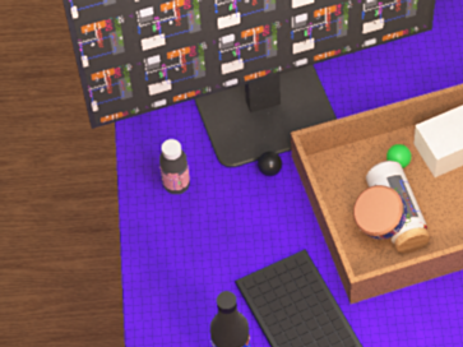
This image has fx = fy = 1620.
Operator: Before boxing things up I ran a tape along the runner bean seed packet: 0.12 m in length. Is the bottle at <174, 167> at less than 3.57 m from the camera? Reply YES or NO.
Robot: YES
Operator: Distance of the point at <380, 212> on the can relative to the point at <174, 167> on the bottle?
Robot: 0.35 m
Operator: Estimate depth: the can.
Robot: 2.63 m
